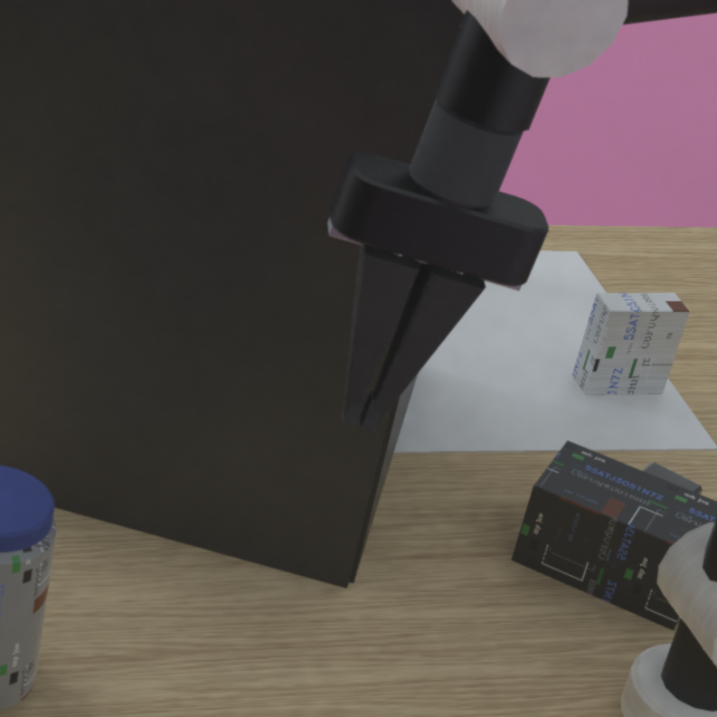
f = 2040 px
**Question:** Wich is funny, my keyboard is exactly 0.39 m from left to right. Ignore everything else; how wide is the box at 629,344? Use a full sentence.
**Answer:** In reality, the box at 629,344 is 0.08 m wide.

